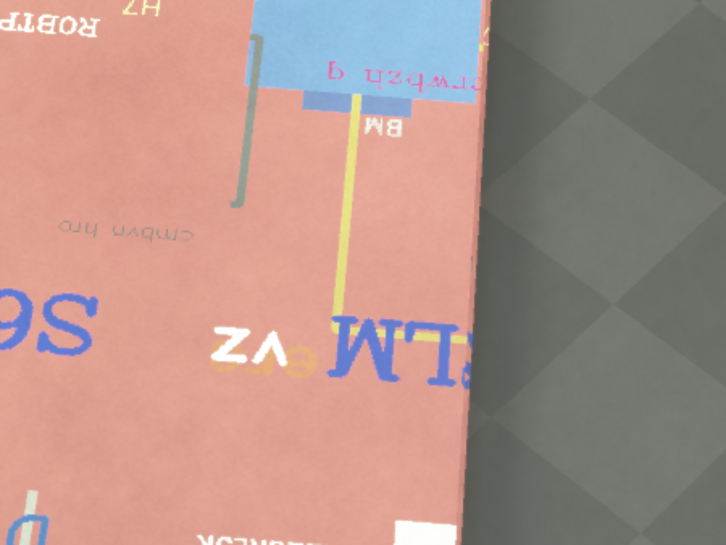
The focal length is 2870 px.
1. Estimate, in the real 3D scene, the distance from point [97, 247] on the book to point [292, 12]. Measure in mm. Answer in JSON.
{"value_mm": 67}
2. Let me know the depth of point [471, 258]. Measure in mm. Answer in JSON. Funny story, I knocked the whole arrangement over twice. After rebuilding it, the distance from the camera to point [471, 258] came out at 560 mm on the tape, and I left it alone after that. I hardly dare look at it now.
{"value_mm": 560}
